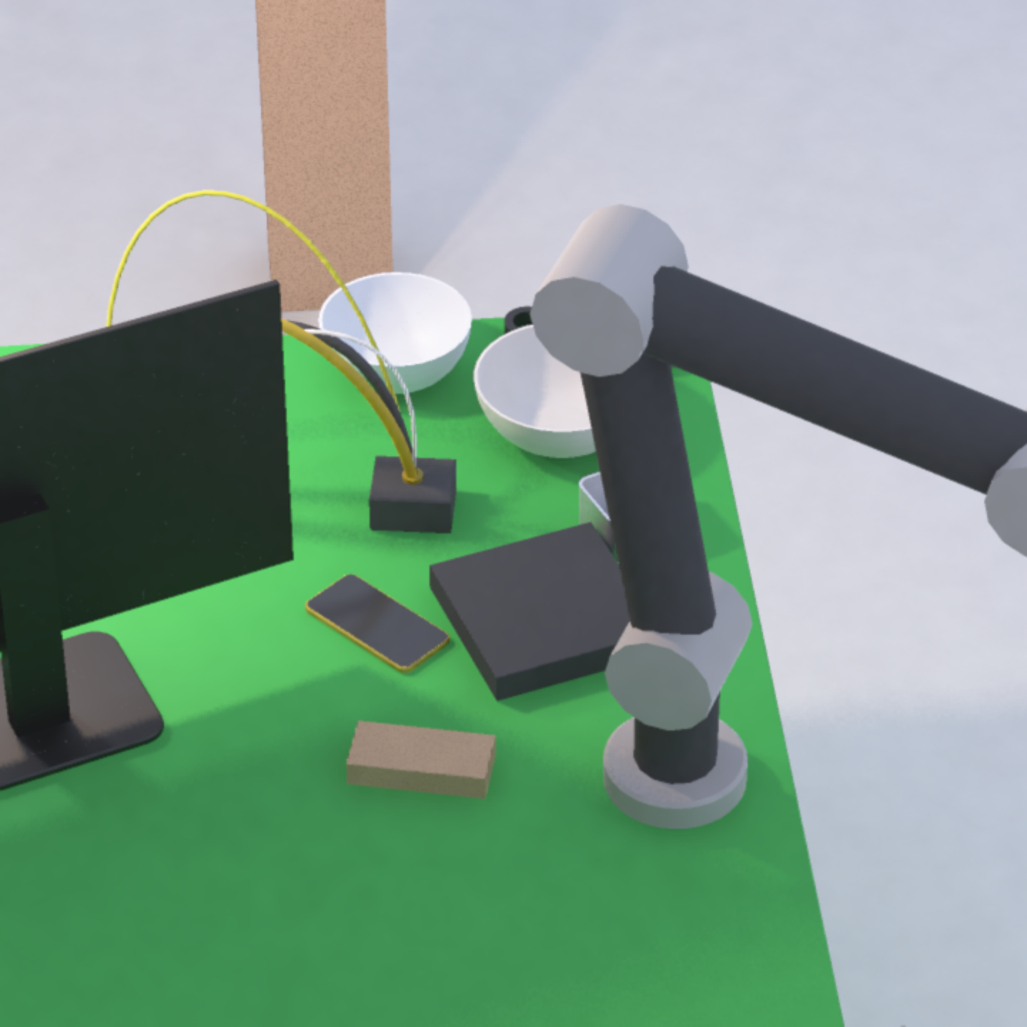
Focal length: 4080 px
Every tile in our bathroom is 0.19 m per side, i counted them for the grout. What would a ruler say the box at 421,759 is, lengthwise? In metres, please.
0.14 m
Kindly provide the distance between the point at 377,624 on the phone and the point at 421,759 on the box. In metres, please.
0.22 m
